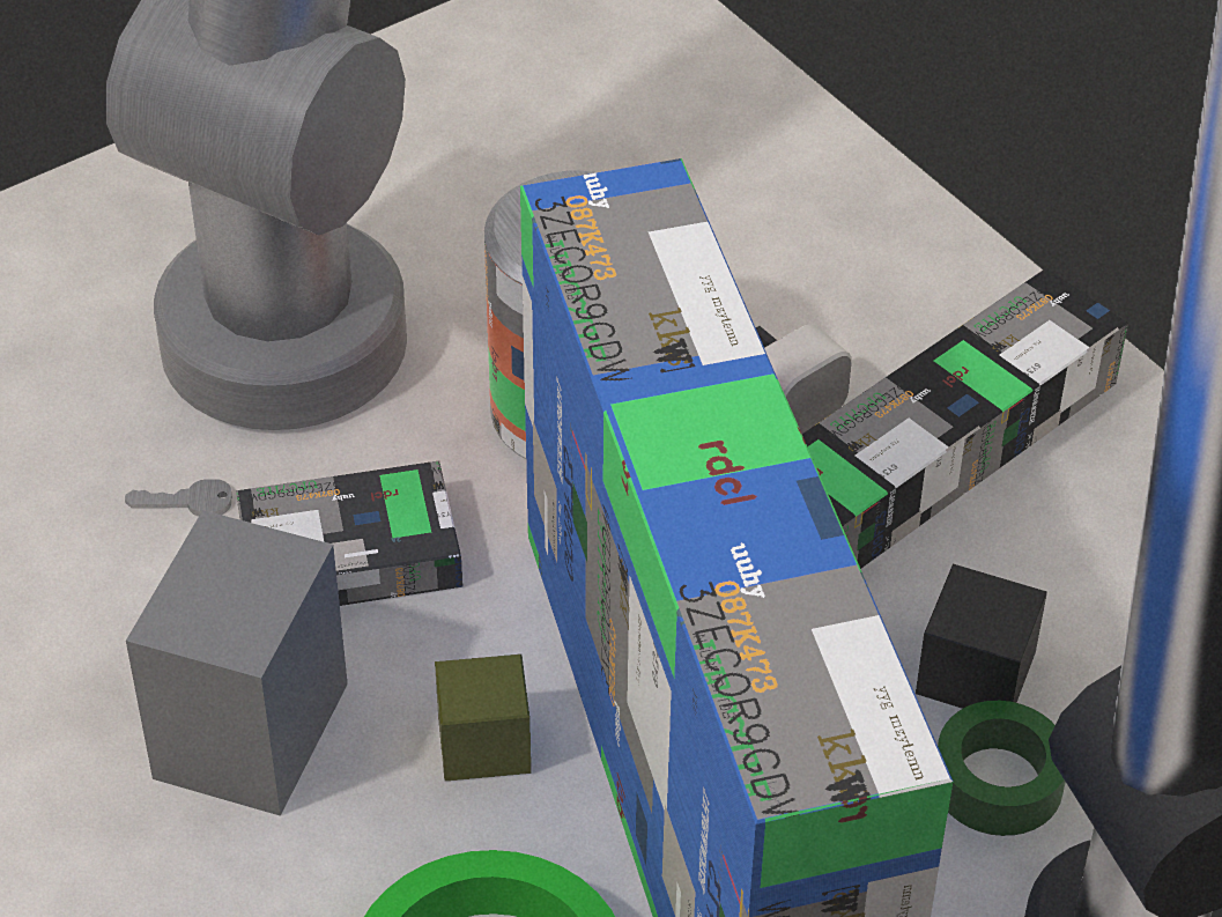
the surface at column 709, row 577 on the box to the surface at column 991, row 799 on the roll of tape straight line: 8.3 in
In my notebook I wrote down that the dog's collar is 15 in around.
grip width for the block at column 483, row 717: 1.3 in
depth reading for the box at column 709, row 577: 33.6 in
